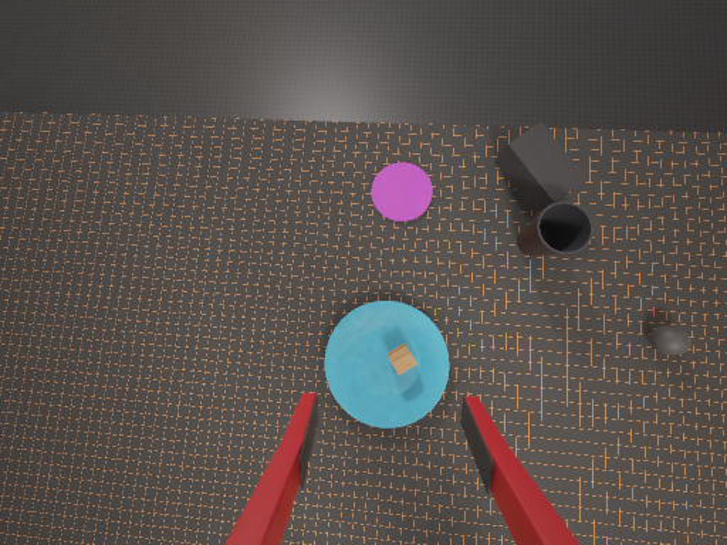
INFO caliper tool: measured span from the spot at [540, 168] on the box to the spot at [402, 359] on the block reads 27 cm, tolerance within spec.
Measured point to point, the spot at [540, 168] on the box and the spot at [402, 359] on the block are 27 cm apart.
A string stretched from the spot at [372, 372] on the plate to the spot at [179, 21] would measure 160.9 cm.
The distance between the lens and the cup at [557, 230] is 36.1 cm.
